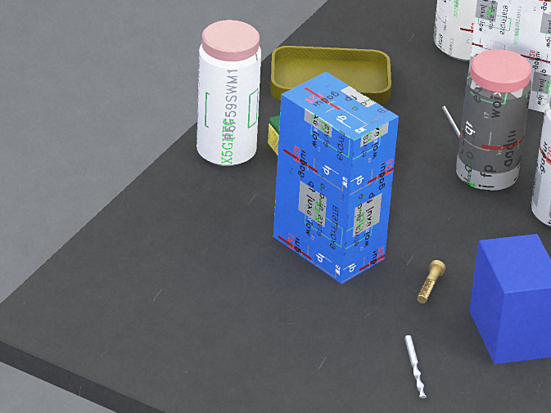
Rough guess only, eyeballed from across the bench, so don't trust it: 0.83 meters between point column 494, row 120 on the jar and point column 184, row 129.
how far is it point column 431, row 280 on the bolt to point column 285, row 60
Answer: around 0.41 meters
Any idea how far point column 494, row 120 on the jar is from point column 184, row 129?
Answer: around 1.73 meters
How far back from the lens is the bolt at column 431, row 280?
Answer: around 2.02 meters
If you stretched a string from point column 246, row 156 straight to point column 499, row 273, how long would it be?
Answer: around 0.36 meters
